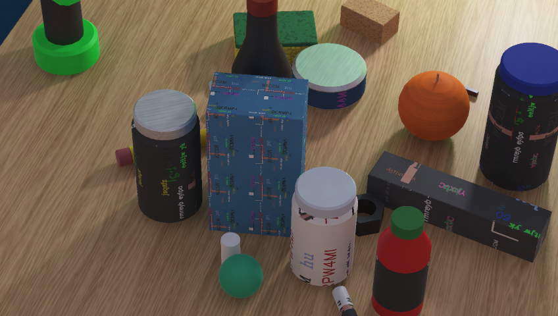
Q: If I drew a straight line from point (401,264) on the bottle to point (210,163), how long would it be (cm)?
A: 21.3
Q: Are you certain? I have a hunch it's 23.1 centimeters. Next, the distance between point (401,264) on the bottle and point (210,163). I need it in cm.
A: 21.3
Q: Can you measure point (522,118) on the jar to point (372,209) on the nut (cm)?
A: 17.8
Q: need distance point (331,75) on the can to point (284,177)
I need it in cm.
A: 22.6
